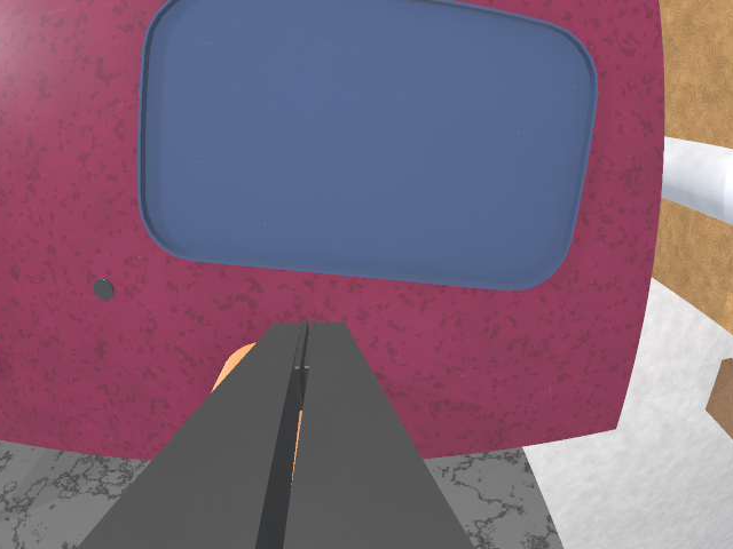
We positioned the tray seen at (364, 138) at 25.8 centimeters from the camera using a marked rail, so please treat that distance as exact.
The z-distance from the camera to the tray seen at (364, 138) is 25.8 centimeters.
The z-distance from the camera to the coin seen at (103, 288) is 29.1 centimeters.
